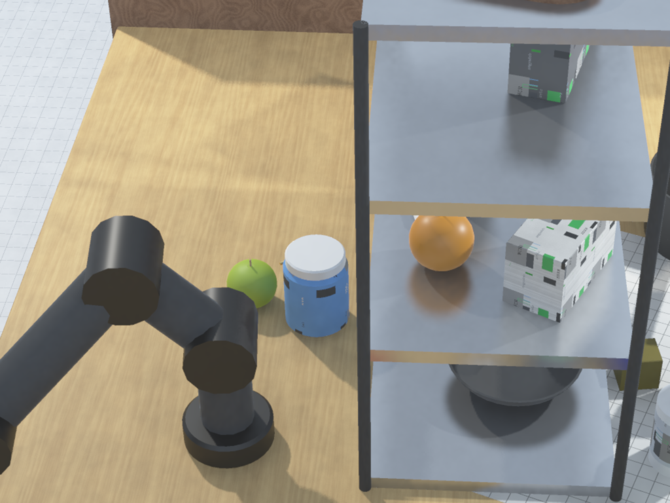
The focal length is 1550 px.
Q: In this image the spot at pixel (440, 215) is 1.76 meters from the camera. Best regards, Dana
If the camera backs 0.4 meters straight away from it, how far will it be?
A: 2.16 meters
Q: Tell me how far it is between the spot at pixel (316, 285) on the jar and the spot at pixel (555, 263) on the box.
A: About 0.45 meters
